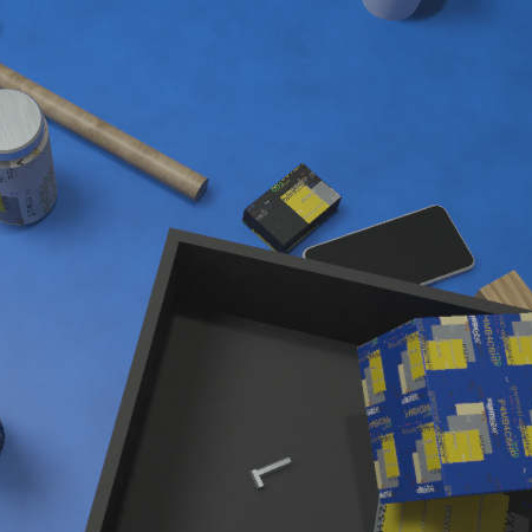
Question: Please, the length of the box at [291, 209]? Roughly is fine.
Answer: close to 8 centimeters

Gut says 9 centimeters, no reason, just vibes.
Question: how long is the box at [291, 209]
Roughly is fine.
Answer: About 8 centimeters, I think.

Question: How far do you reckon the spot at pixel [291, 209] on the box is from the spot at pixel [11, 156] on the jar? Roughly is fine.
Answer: roughly 26 centimeters

